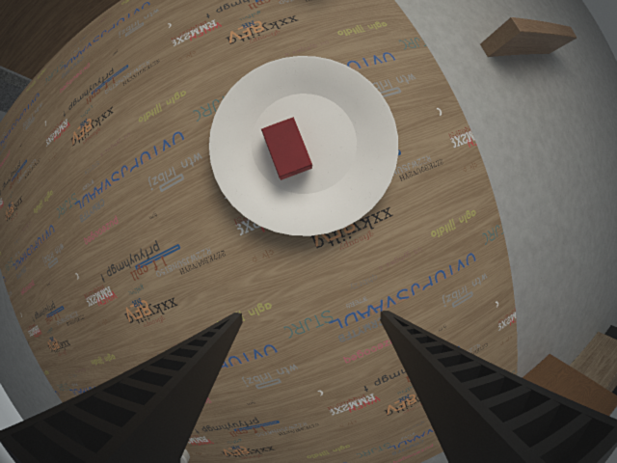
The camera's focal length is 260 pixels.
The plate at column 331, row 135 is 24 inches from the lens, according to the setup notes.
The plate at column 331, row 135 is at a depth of 24 inches.
